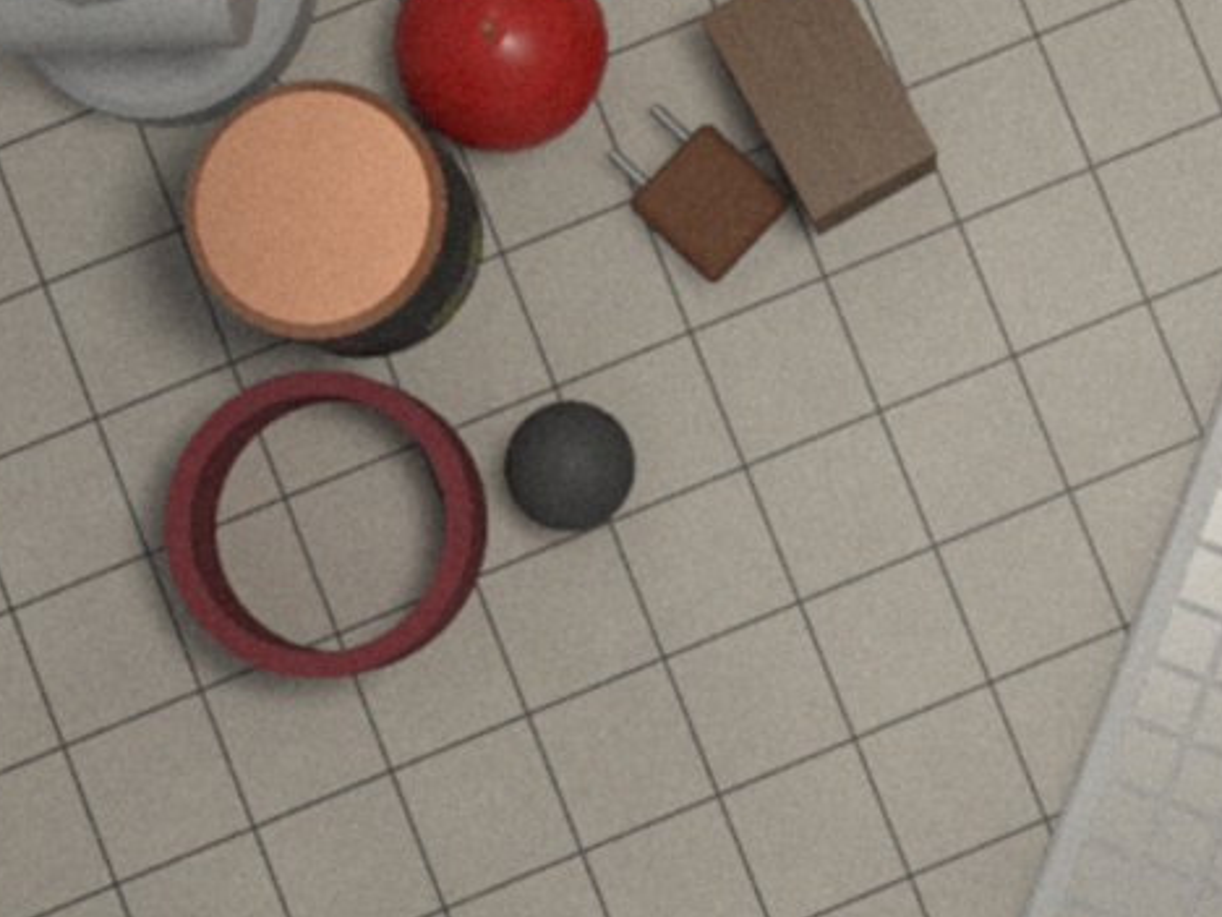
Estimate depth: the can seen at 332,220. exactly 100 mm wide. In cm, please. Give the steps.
True size ≈ 10.0 cm (given)
Edges: (263, 328), (405, 115)
Size in the image = √((405 - 263)² + (328 - 115)²) = 256 px
Focal length ≈ 4120 px
Depth = focal length × true size / size in the image = 4120 × 10.0 / 256 = 160.9 cm
